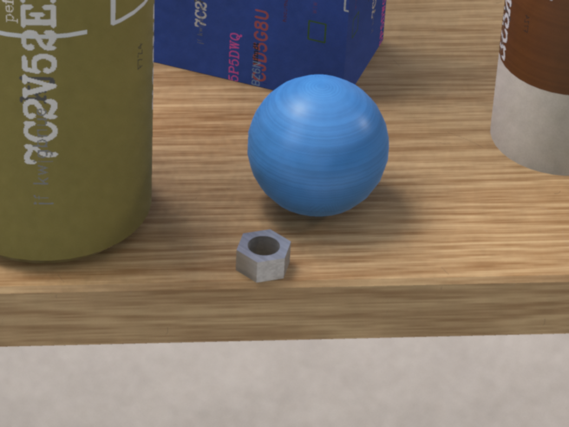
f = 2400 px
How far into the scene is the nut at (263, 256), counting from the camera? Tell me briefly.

Around 0.929 m.

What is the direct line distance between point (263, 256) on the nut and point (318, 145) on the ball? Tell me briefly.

Around 0.048 m, point to point.

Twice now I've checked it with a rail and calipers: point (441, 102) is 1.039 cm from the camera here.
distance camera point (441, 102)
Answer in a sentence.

1.039 cm can't be right. It looks like about 1.039 m.

